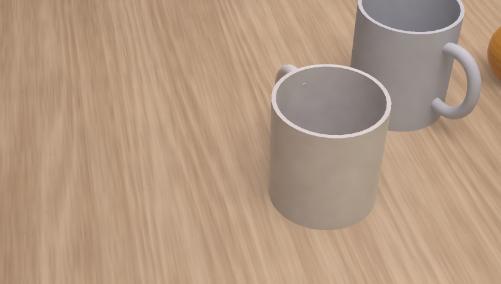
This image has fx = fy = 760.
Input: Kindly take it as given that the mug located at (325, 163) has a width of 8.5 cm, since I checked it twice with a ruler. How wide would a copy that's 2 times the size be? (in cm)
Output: 17 cm.
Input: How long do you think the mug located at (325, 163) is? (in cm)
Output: Approx. 12.9 cm.
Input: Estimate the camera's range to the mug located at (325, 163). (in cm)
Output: Approx. 54.8 cm.
